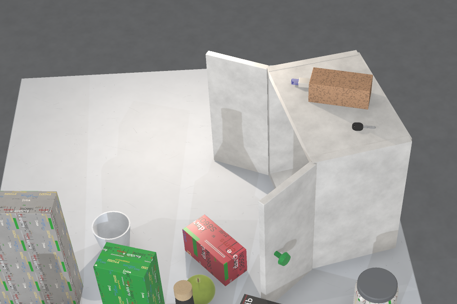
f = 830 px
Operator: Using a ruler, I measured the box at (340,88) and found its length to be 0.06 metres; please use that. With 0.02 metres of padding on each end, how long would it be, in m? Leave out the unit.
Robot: 0.1
